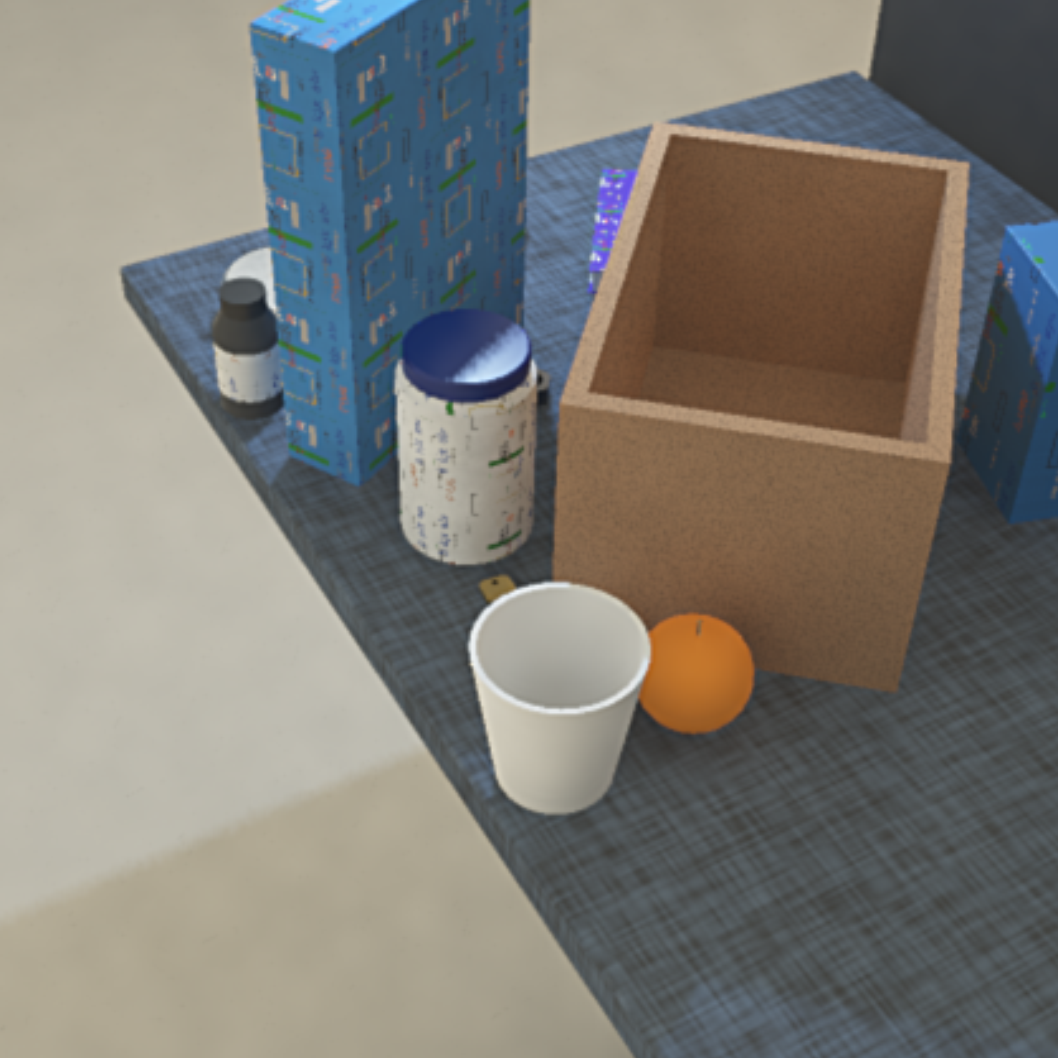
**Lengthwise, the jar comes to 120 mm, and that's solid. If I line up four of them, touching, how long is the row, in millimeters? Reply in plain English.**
It works out to 480 mm.

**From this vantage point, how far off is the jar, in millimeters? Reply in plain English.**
The depth is 785 mm.

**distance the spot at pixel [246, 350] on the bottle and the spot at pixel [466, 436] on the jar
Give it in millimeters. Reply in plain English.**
165 mm

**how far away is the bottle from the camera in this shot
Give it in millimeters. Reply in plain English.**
The camera is 891 mm from the bottle.

